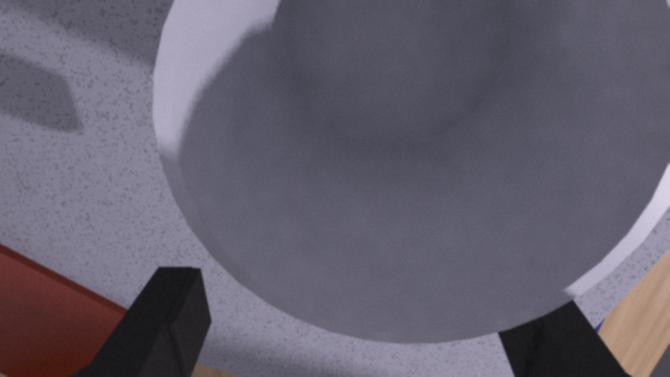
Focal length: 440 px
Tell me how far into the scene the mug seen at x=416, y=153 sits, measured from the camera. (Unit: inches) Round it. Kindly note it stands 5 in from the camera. 5 in
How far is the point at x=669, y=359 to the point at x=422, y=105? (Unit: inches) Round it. 6 in
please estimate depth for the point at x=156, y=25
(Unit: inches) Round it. 5 in
